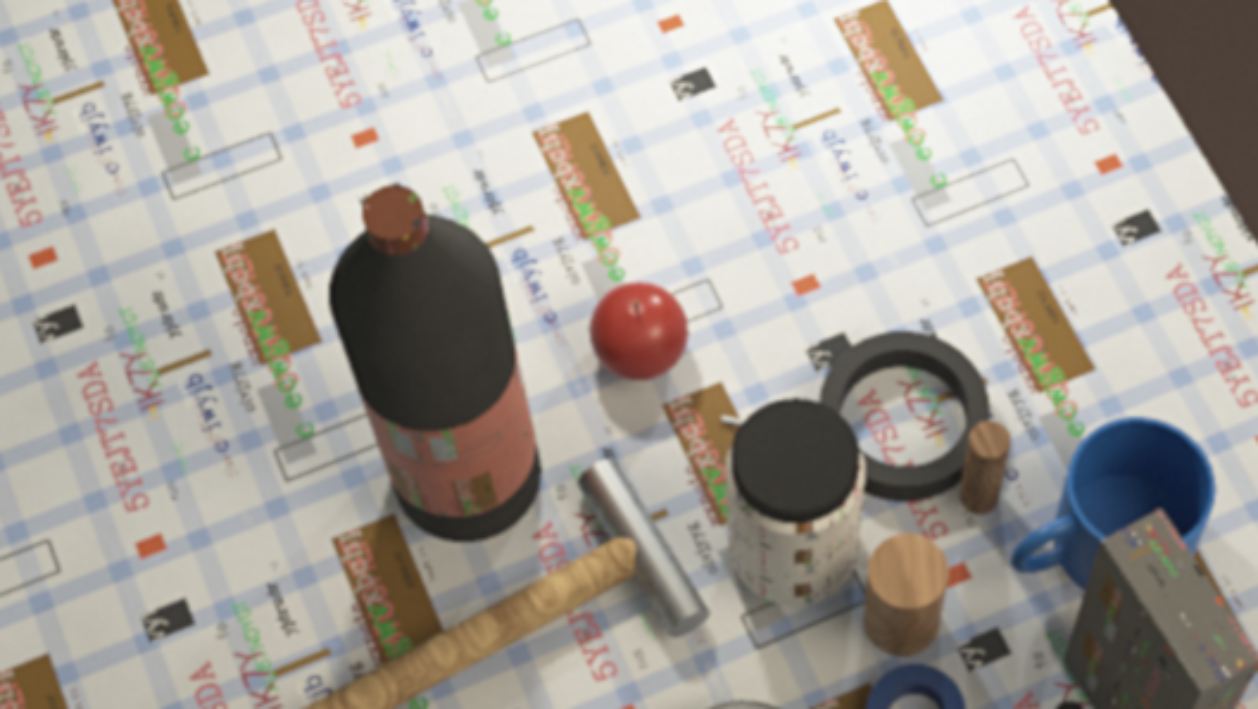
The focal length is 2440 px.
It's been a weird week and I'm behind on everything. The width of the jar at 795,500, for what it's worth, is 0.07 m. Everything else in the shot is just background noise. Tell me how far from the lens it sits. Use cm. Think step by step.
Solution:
True span = 7.0 cm (given)
Opposite edges: (728, 500), (862, 500)
Span in the image = 862 - 728 = 134 px
Depth = focal length * true span / span in the image = 2440 * 7.0 / 134 = 127.5 cm
